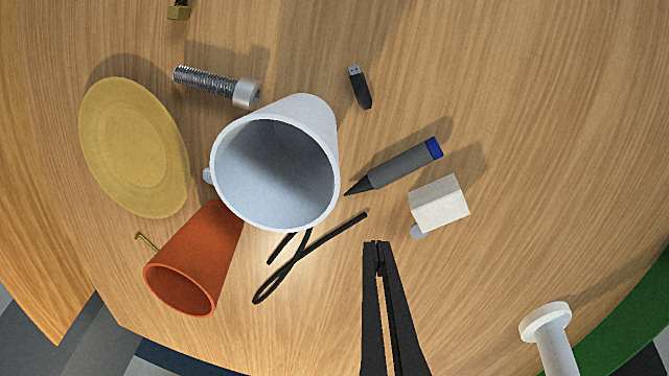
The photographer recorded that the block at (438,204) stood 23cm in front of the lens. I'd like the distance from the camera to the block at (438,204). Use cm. 23 cm
